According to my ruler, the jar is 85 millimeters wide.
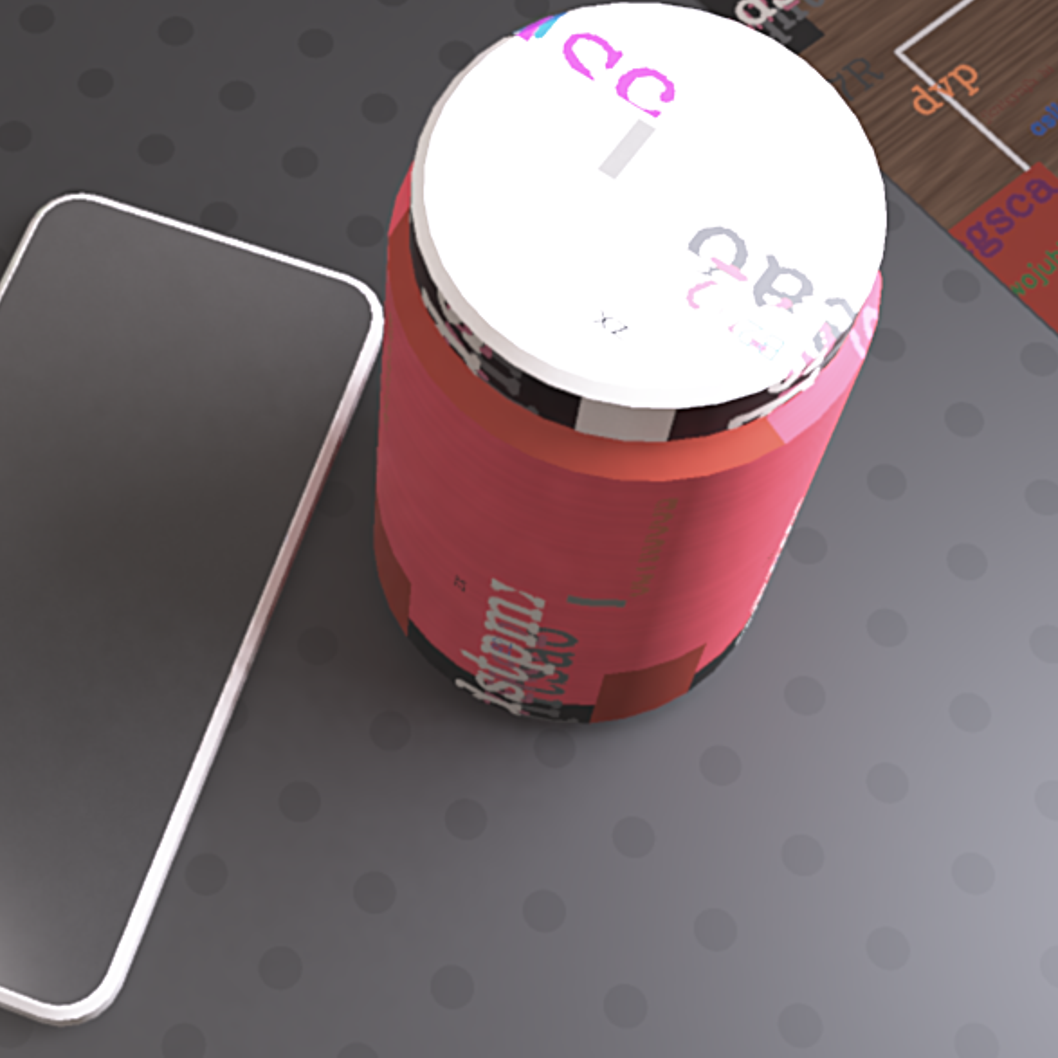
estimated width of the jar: 85 millimeters
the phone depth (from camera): 544 millimeters
